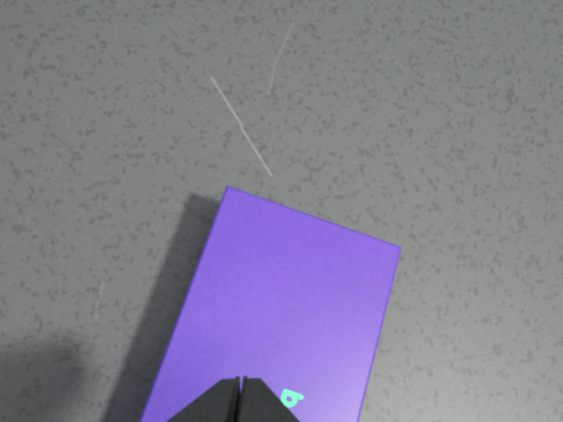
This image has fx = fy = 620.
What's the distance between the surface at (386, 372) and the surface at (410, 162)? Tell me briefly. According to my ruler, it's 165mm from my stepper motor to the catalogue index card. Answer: About 94mm.
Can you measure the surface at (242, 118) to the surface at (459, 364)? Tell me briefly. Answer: Estimated: 140mm.
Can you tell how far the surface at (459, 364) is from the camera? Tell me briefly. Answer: Looks like 256mm.
